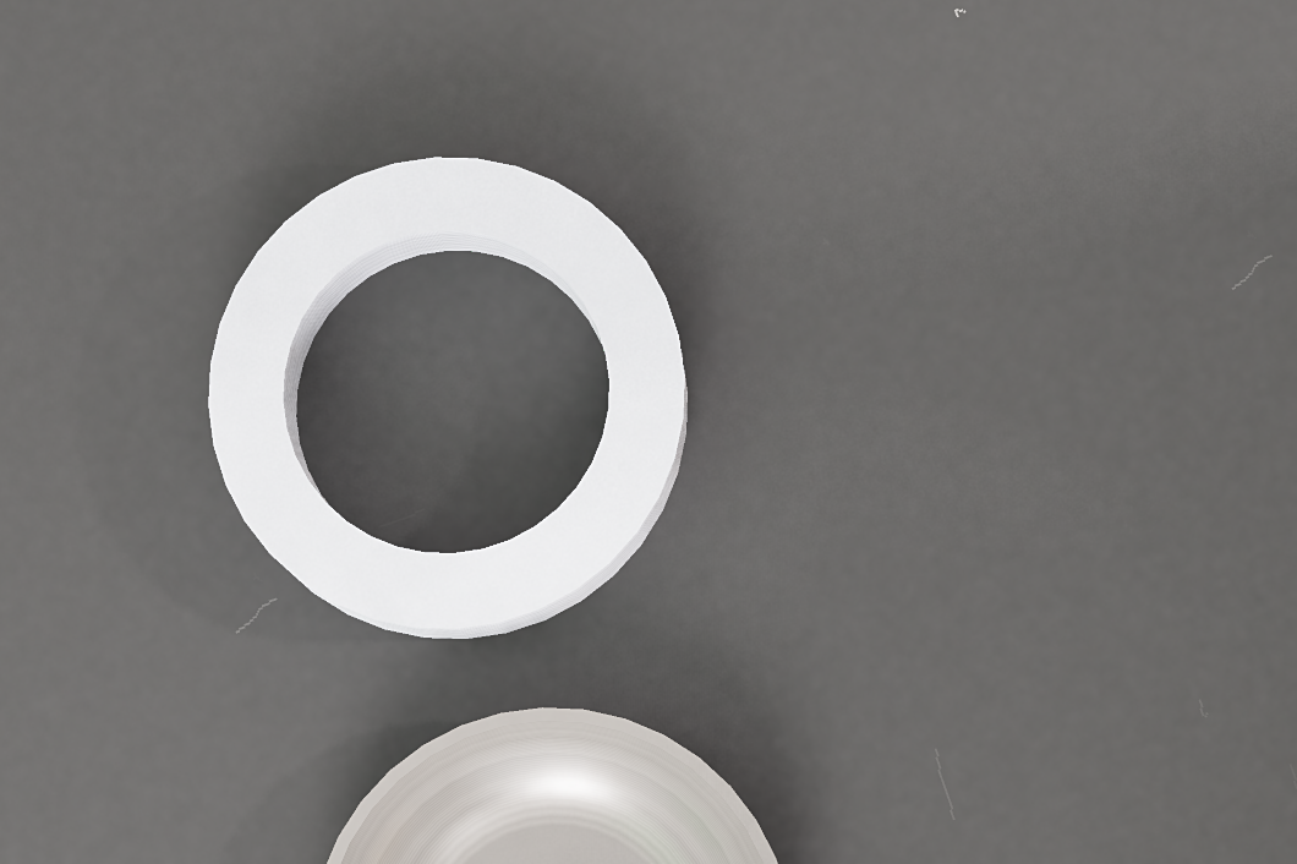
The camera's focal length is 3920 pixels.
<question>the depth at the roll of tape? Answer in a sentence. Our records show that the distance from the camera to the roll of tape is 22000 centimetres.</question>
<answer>That 22000 centimetres doesn't fit this picture. I'd estimate 91.6 centimetres.</answer>
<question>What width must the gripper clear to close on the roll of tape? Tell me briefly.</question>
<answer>Probably around 11.3 centimetres.</answer>
